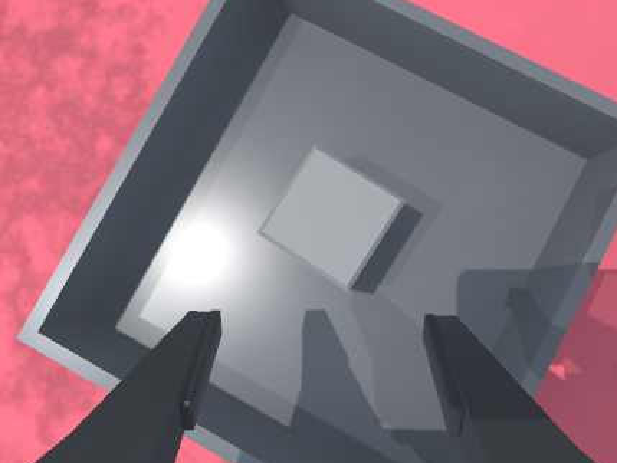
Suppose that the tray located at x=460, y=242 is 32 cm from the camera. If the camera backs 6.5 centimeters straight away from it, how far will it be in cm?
38.5 centimeters.
